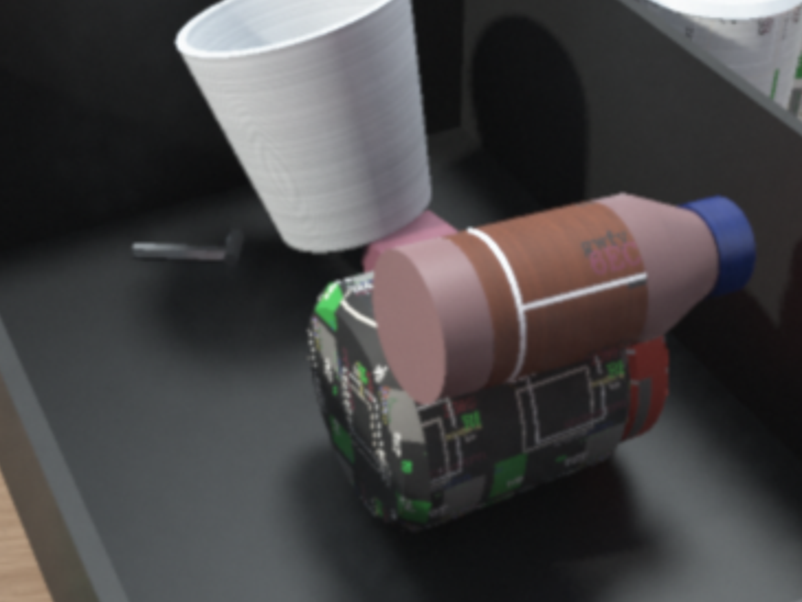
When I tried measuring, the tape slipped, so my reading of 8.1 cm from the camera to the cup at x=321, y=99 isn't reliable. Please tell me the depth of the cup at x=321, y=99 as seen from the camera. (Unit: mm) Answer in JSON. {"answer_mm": 495}
